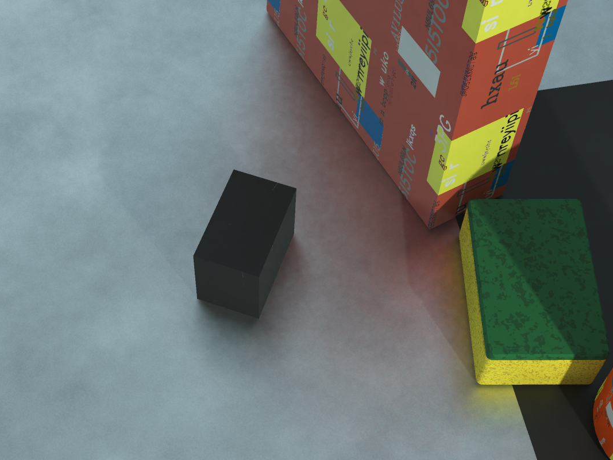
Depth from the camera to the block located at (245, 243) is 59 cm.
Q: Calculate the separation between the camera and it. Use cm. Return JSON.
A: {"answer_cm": 59}
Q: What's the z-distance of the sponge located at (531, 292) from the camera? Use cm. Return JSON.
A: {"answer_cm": 59.1}
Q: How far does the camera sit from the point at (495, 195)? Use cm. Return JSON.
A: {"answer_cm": 66.7}
